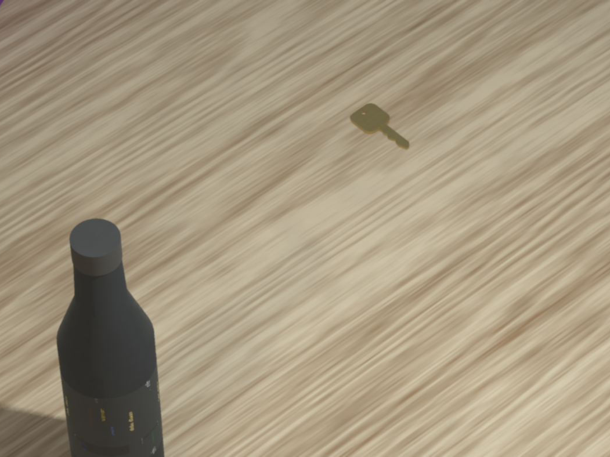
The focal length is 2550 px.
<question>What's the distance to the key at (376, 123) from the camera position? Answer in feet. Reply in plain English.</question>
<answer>Its depth is about 6.1 feet.</answer>
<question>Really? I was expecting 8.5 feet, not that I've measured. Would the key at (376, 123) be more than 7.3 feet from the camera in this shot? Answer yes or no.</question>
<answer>No</answer>
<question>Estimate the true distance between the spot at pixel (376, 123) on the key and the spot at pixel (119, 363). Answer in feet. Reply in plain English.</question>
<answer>That's roughly 1.3 feet.</answer>
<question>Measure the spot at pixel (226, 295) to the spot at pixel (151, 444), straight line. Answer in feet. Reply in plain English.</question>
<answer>0.6 feet or so.</answer>
